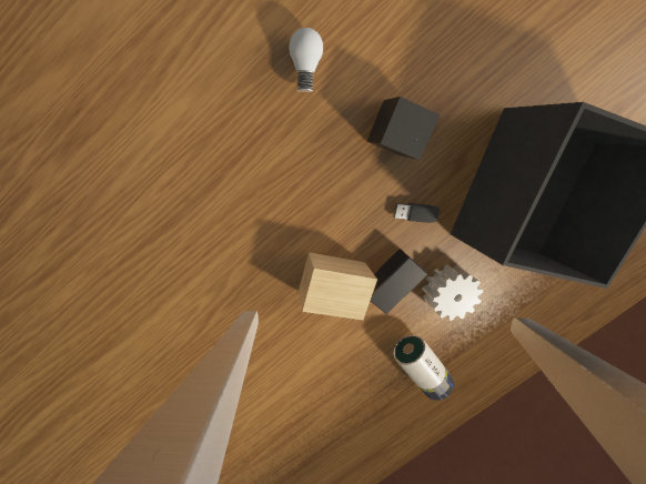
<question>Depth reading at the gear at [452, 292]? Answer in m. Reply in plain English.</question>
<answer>The distance from the camera to the gear at [452, 292] is 0.282m.</answer>
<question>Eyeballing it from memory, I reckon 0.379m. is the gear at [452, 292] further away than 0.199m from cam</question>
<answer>Yes.</answer>
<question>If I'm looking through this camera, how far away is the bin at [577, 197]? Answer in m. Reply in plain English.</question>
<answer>The depth at the bin at [577, 197] is 0.282m.</answer>
